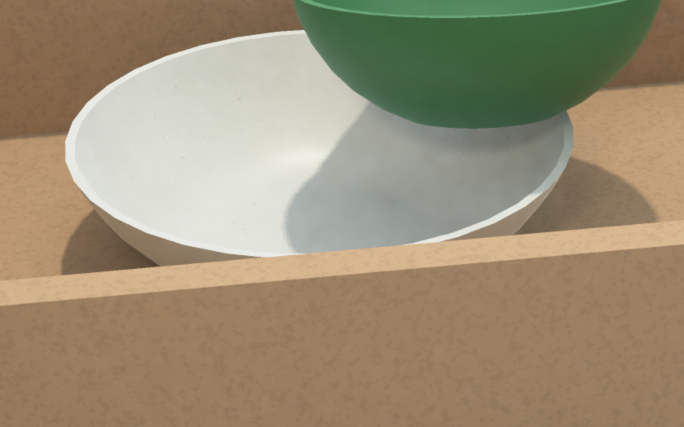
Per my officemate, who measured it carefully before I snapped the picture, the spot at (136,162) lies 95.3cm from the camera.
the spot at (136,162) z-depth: 95.3cm.
